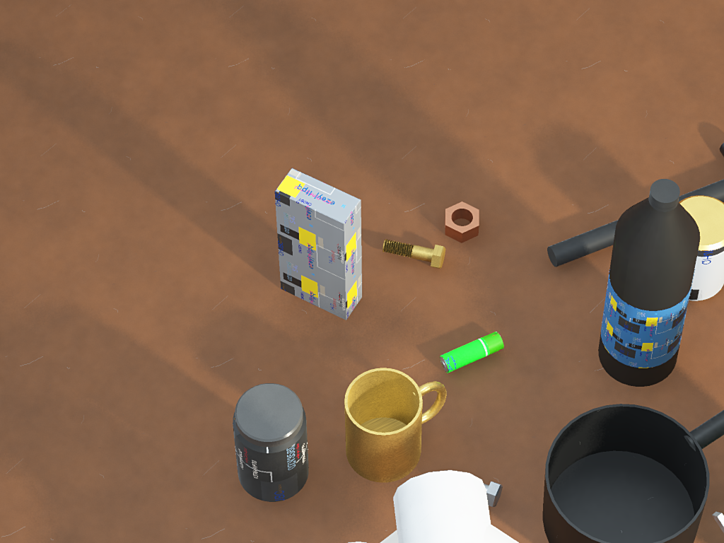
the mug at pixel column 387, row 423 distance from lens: 2.6 meters
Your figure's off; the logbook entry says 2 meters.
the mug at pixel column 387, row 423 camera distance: 2 meters
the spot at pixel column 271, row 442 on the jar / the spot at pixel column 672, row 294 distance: 0.3 meters
